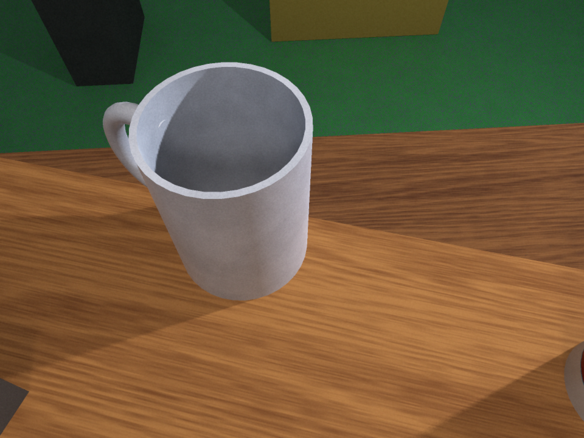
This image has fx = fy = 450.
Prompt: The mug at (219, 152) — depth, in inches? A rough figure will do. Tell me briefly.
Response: The camera is separated from the mug at (219, 152) by 10 inches.

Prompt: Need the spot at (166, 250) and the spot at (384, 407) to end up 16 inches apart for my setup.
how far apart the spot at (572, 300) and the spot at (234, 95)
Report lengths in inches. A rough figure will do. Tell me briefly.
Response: The spot at (572, 300) and the spot at (234, 95) are 8 inches apart.

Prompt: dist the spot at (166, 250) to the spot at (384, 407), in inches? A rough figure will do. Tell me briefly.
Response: Going straight from the spot at (166, 250) to the spot at (384, 407) covers 6 inches.

